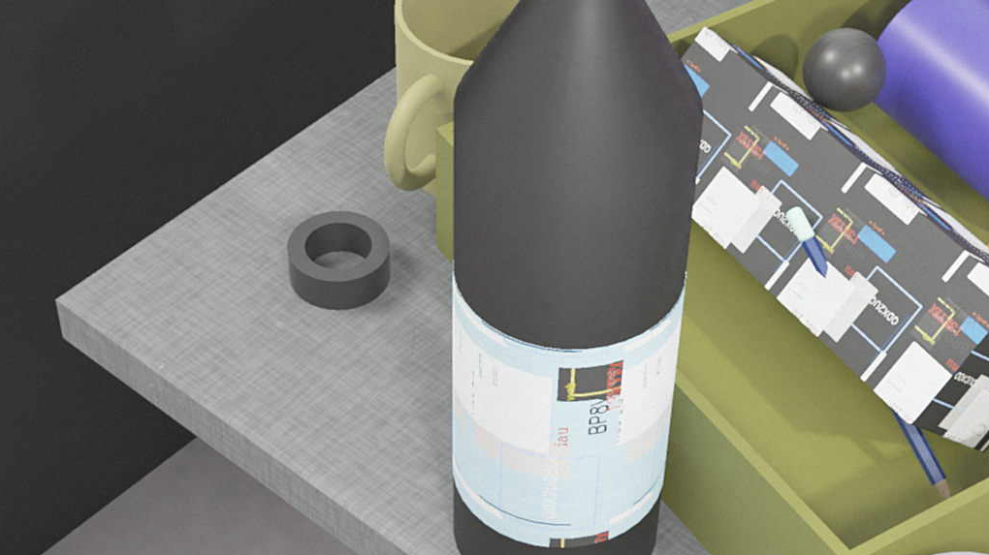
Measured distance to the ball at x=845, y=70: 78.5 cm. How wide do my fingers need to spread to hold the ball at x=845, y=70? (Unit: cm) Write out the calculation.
Distance from the camera ≈ 78.5 cm (your figure)
Edge pixels: (803, 70), (886, 70)
Span in the image = 886 - 803 = 83 px
Focal length ≈ 2150 px
Real span = distance from the camera × span in the image / focal length = 78.5 × 83 / 2150 = 3.0 cm
